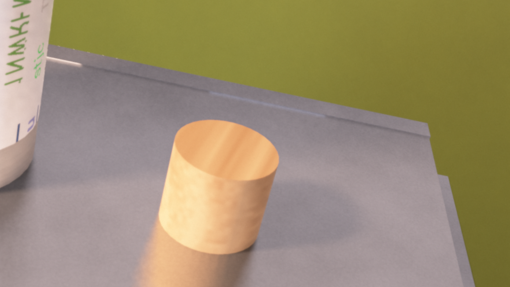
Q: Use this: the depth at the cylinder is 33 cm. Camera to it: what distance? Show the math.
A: Distance = 33.0 cm (from the question)
So the depth is 33.0 cm.
